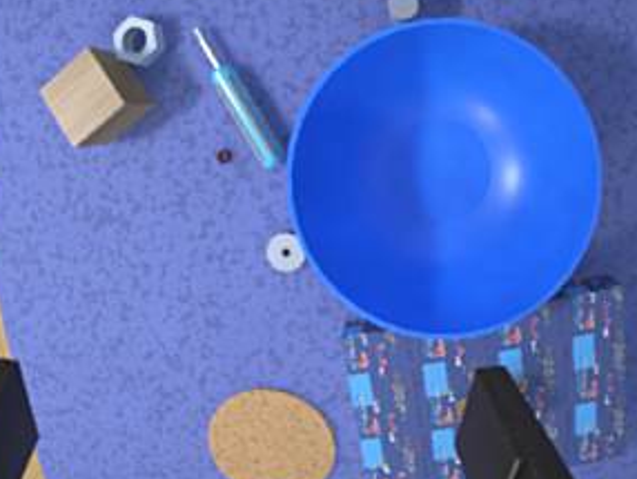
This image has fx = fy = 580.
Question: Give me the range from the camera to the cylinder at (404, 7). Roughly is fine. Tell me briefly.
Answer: Depth: 0.34 m.

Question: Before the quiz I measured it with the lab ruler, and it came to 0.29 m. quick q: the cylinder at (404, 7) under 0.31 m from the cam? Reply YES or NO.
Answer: YES

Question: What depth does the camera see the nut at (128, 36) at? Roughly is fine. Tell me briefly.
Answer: The depth is 0.33 m.

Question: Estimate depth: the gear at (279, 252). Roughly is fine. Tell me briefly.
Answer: 0.35 m from the camera.

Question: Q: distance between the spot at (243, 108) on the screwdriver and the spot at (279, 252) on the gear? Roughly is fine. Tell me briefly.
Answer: Straight line: 0.09 m.

